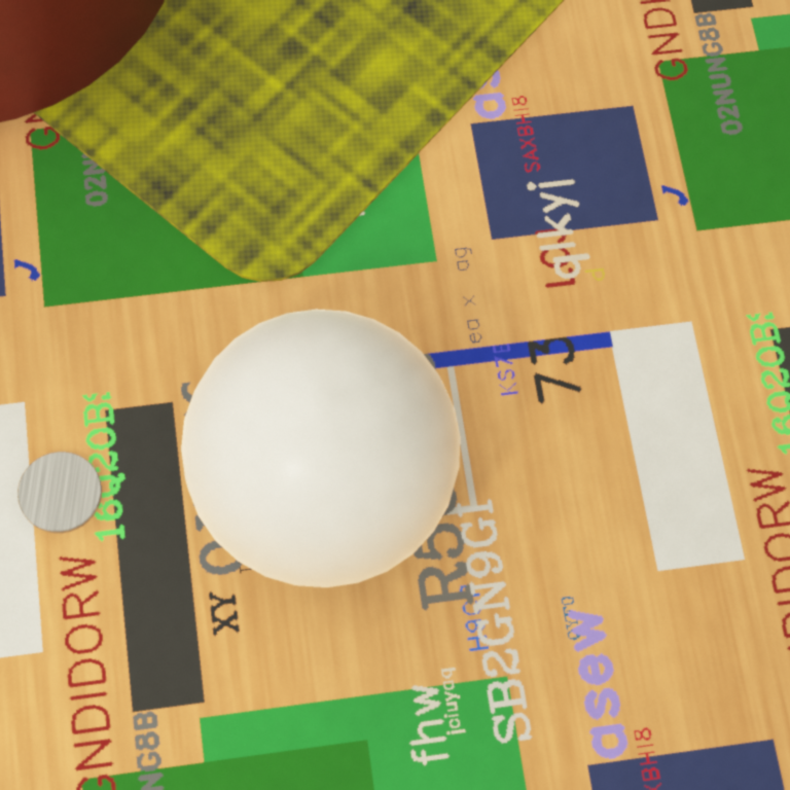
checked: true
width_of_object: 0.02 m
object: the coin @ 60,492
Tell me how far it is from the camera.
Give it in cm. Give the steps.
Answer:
True size ≈ 2.0 cm (given)
Endpoints: (18, 492), (101, 492)
Size in the image = 101 - 18 = 83 px
Focal length ≈ 1630 px
Distance = focal length * true size / size in the image = 1630 * 2.0 / 83 = 39.3 cm
